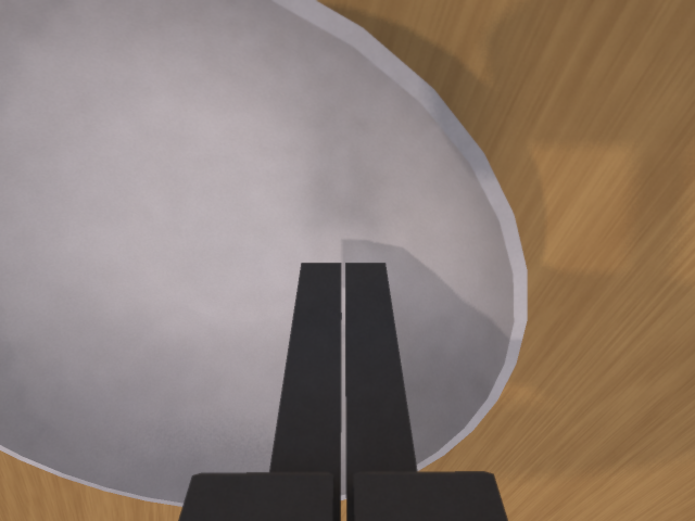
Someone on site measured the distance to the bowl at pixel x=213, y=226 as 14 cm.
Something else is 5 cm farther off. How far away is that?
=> 19 cm.
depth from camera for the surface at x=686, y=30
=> 10.8 cm.
